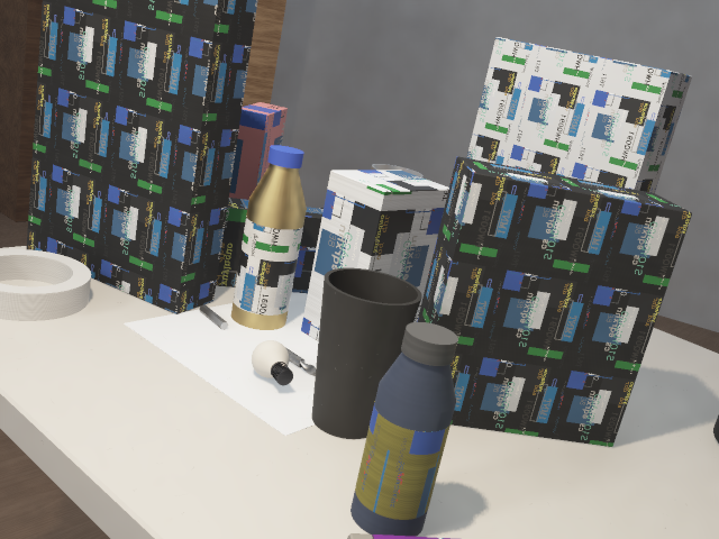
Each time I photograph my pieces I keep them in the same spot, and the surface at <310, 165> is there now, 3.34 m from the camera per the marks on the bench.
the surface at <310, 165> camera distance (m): 3.34
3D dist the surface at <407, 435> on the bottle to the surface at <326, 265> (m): 0.21
